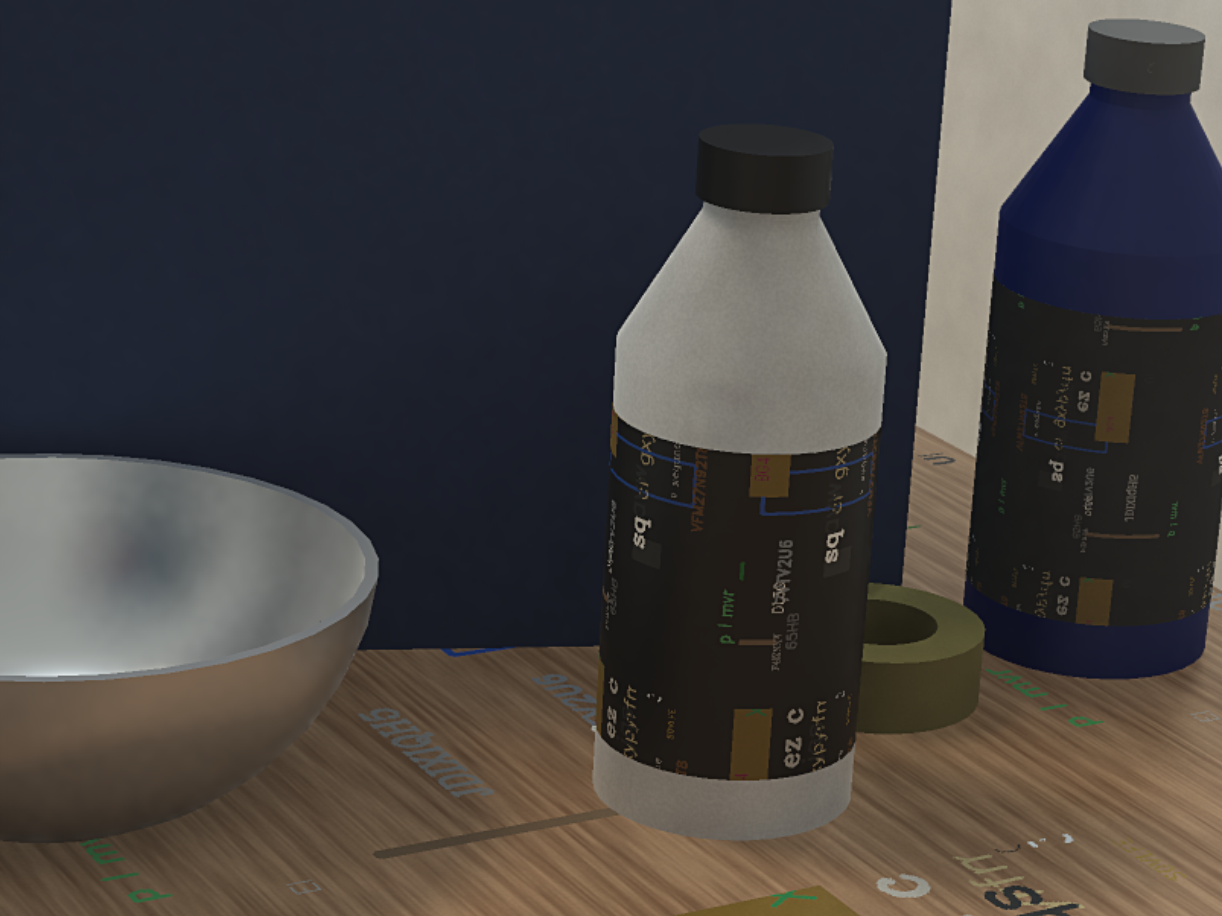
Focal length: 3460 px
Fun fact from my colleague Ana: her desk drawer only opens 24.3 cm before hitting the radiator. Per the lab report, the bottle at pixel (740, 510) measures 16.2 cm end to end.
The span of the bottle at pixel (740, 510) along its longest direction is 16.2 cm.
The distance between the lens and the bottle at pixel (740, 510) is 76.2 cm.
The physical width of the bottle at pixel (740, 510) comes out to 6 cm.
